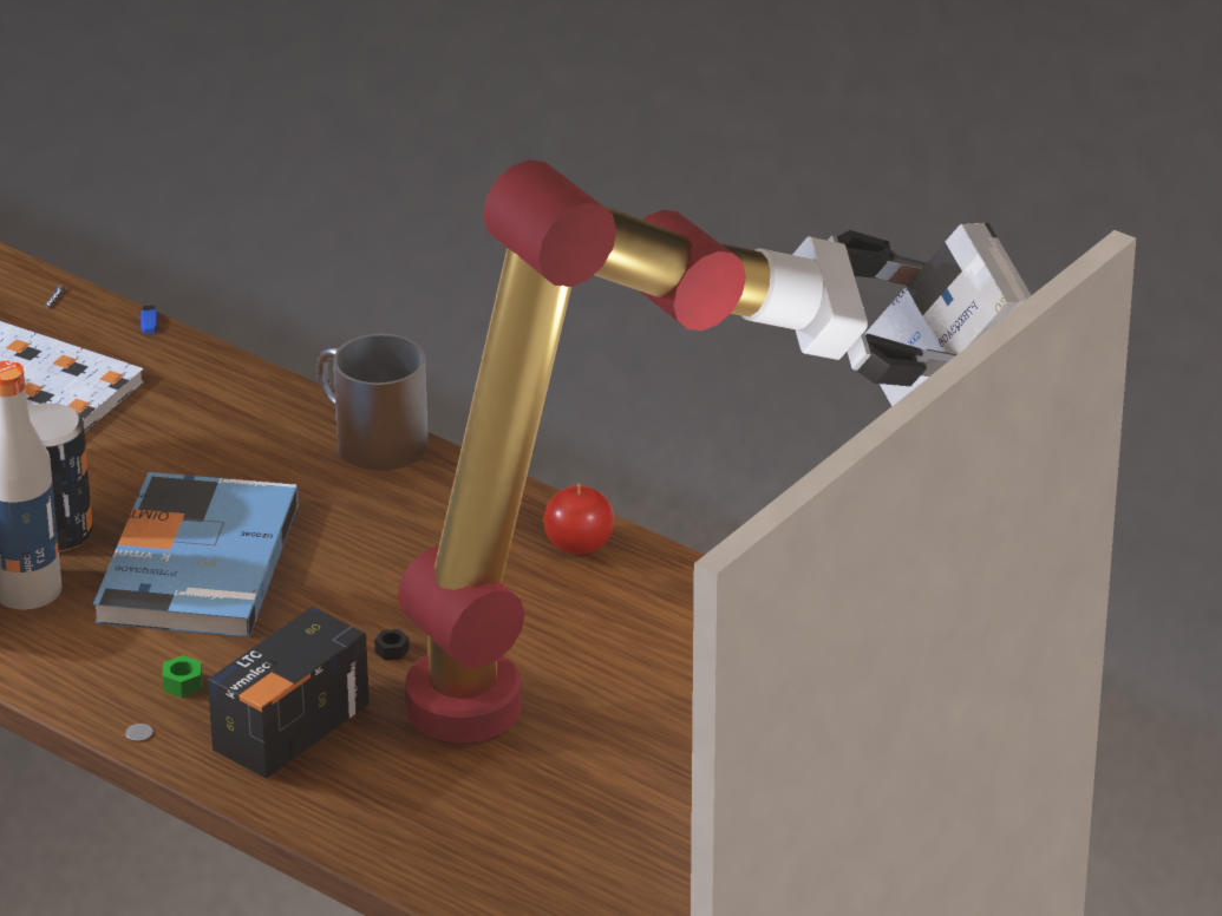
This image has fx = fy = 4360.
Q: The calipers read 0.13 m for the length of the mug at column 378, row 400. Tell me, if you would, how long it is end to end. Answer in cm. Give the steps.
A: Real span ≈ 13.0 cm (from the question)
Answer: 13.0 cm
